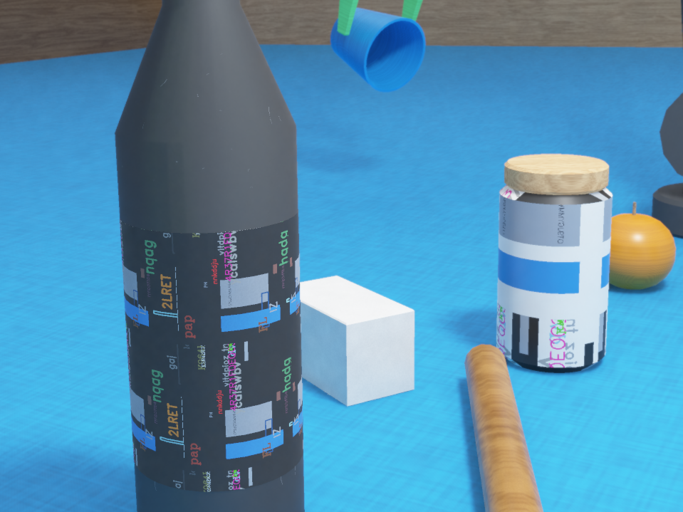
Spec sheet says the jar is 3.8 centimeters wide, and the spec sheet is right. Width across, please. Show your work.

Physical span ≈ 3.8 cm (given)
No estimate is needed, so the answer is 3.8 cm.
